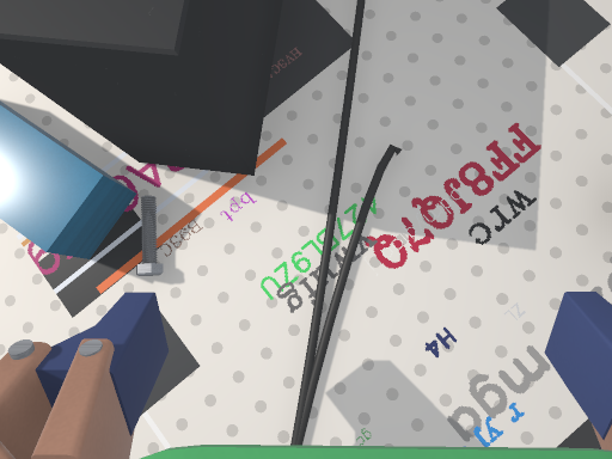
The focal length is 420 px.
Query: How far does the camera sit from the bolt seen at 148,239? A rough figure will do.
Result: approx. 17 centimetres
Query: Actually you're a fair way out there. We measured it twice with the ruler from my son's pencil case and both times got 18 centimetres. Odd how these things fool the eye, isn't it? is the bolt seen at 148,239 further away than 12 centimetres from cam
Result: yes
